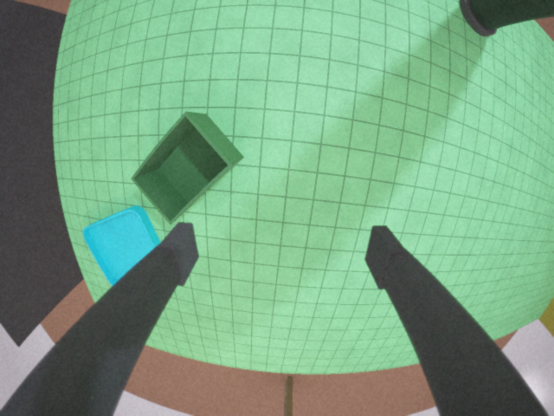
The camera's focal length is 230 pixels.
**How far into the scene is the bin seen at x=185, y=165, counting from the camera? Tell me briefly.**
The bin seen at x=185, y=165 sits 31.1 cm from the camera.

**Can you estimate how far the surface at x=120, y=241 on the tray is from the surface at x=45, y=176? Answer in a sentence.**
The 3D distance between the surface at x=120, y=241 on the tray and the surface at x=45, y=176 comes to 52.6 cm.

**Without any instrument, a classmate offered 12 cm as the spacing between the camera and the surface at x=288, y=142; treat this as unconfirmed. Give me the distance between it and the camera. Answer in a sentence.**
Measured from the camera, the surface at x=288, y=142 is 29.7 cm away.

